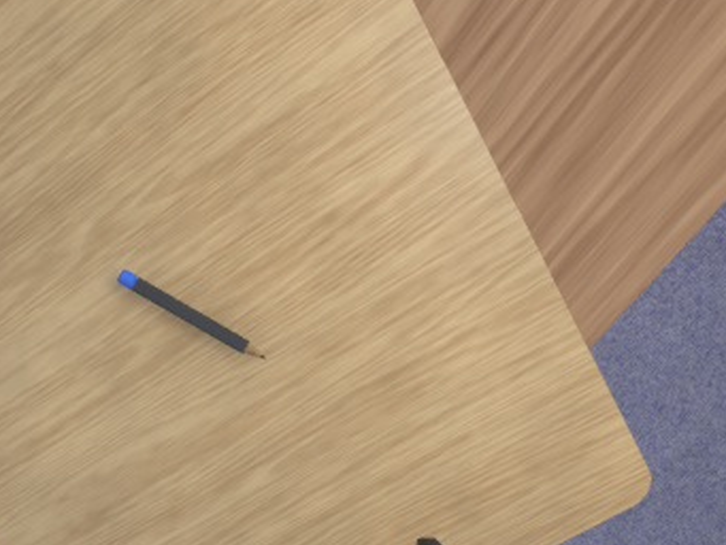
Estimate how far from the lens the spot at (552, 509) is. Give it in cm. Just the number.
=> 36.1
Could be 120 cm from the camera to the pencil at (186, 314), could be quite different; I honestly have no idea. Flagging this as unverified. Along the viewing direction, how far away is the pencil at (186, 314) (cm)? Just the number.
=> 28.7
